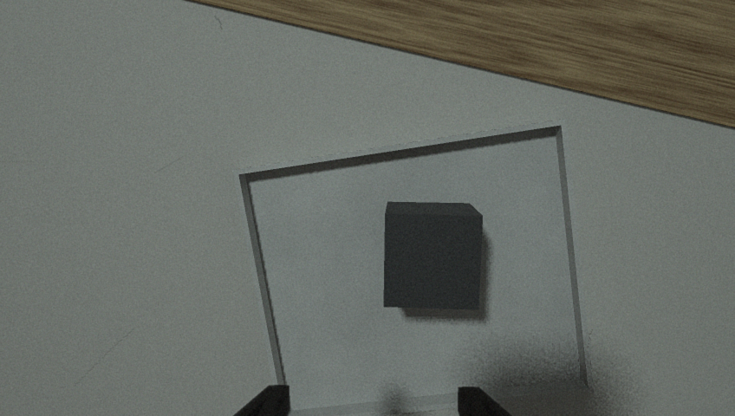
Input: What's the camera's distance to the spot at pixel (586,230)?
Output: About 238 millimetres
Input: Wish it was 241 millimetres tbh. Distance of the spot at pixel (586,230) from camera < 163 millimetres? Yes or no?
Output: No
